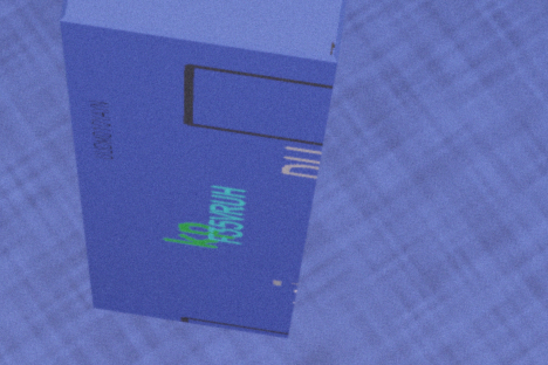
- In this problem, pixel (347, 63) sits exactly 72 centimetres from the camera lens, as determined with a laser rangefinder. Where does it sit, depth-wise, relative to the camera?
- In camera coordinates, pixel (347, 63) has a depth of 72 centimetres.
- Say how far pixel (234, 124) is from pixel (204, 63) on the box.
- A straight line from pixel (204, 63) on the box to pixel (234, 124) would be 3.5 centimetres long.
